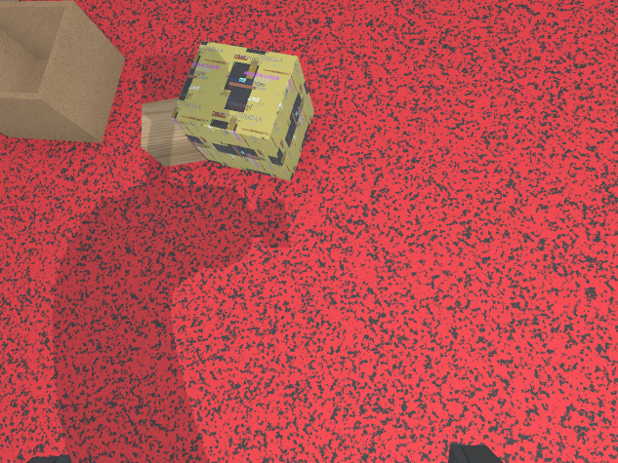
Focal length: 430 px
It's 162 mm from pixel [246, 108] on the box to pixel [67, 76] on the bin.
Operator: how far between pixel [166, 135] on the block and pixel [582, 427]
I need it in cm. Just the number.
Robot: 34.1
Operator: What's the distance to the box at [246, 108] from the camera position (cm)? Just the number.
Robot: 28
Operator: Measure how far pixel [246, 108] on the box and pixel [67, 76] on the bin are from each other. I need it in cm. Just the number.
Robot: 16.2
